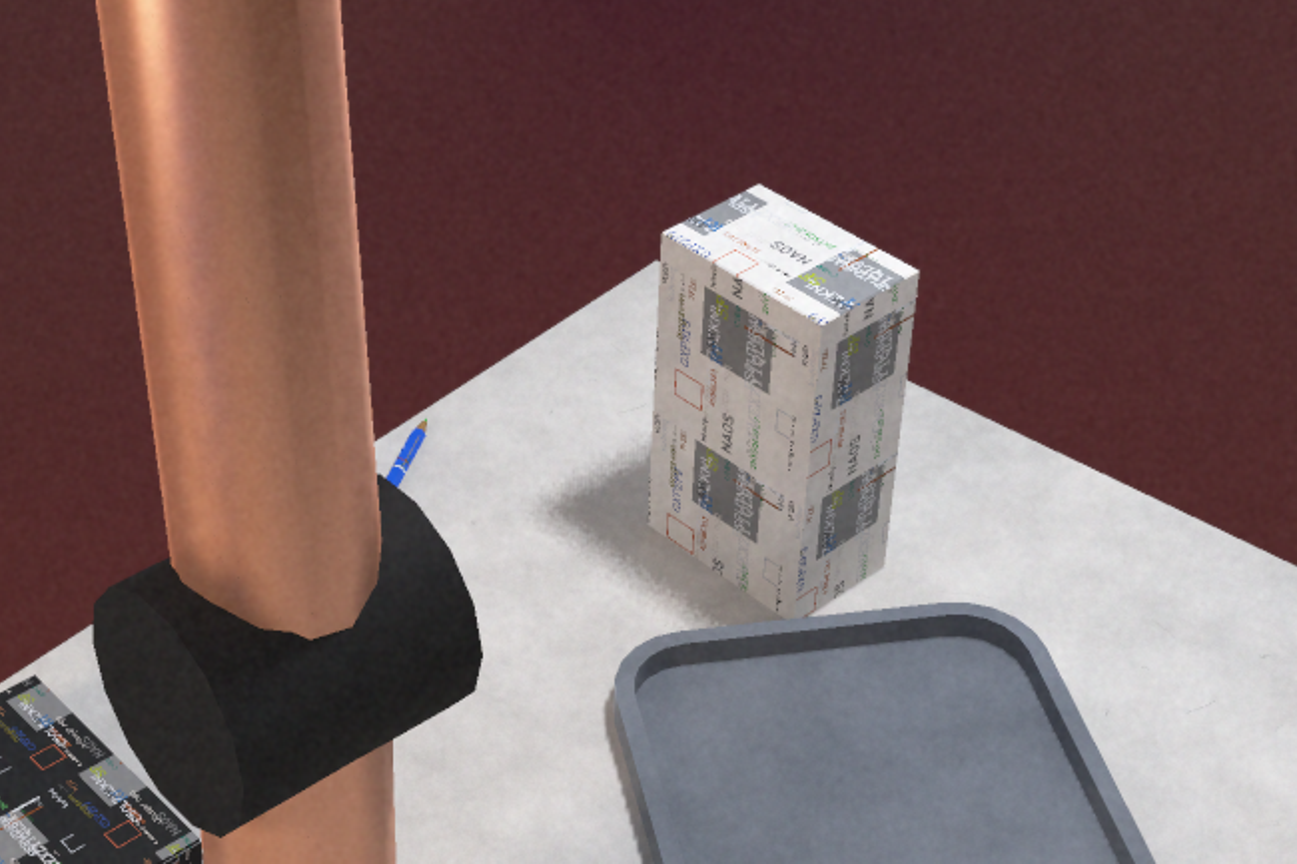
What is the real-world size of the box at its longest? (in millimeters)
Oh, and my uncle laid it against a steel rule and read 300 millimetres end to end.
300 millimetres end to end.
